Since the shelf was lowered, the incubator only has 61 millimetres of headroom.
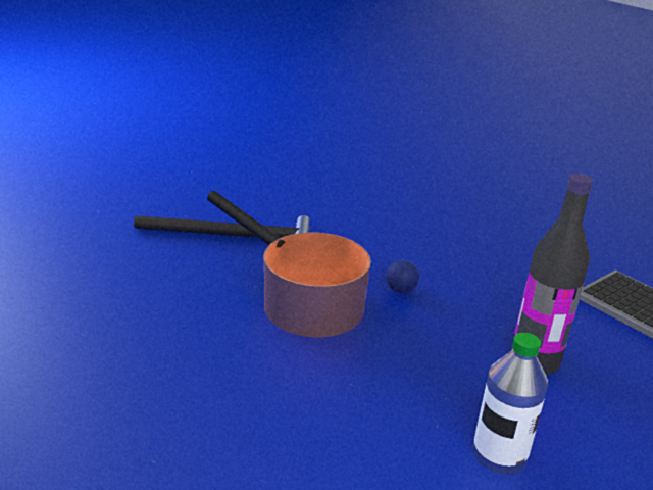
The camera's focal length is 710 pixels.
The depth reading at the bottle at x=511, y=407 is 826 millimetres.
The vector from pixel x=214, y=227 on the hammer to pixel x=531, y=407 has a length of 728 millimetres.
